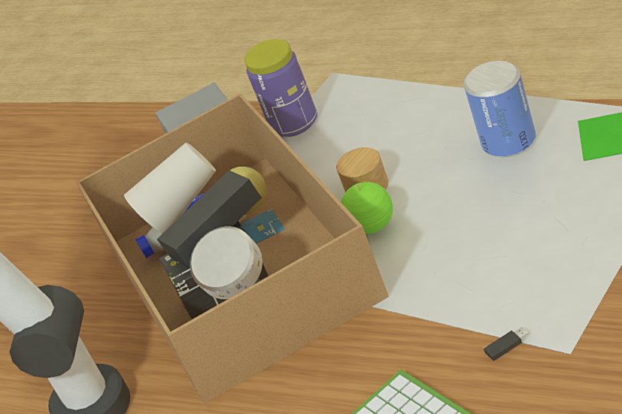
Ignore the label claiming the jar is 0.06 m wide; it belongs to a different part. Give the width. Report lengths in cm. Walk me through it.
Distance ≈ 194.8 cm
Edge pixels: (257, 97), (304, 78)
Size in the image = √((304 − 257)² + (97 − 78)²) = 51 px
Focal length ≈ 1360 px
Physical size = distance × size in the image / focal length = 194.8 × 51 / 1360 = 7.3 cm
